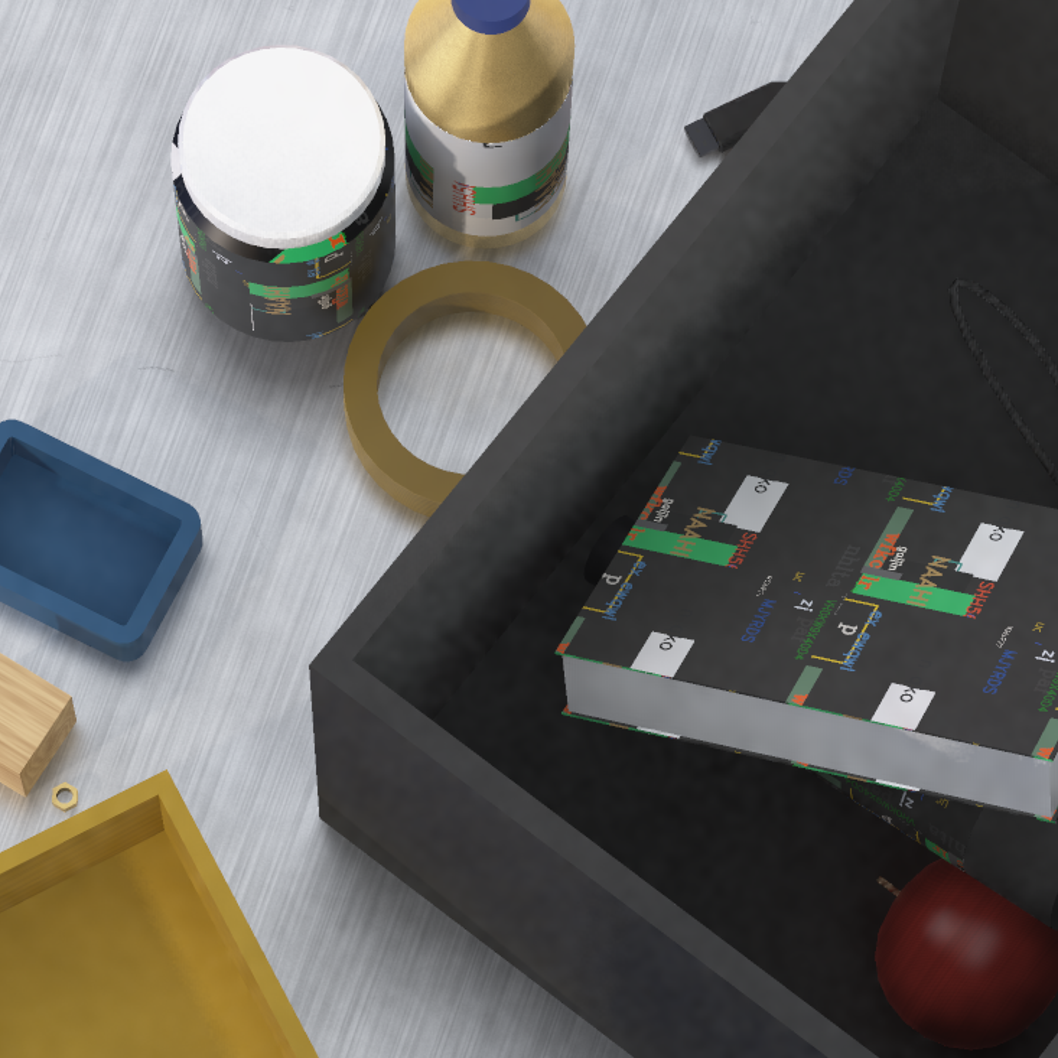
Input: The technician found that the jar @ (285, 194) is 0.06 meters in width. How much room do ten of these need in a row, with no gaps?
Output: 0.6 meters
